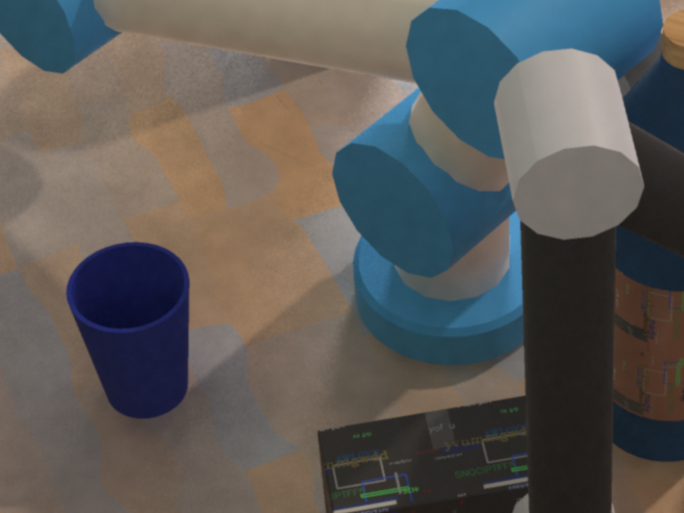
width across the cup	6 centimeters.
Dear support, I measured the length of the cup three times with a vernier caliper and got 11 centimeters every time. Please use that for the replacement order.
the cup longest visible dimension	11 centimeters.
